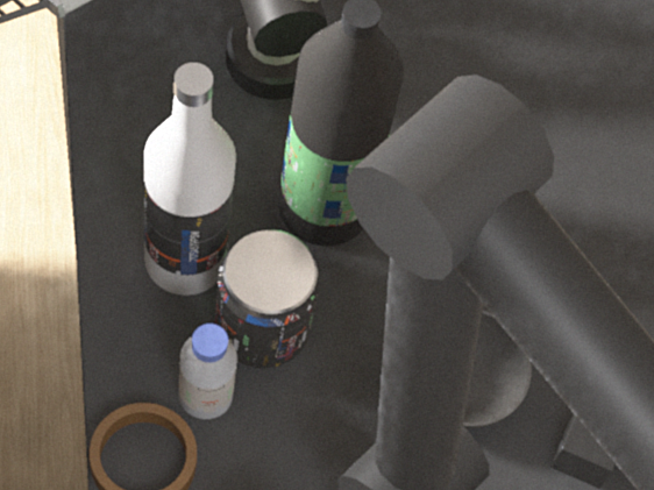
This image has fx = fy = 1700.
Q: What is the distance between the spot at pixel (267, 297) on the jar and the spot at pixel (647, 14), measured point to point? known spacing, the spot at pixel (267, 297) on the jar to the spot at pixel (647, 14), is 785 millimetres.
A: 785 millimetres.
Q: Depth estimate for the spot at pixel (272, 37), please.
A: ~2191 millimetres.
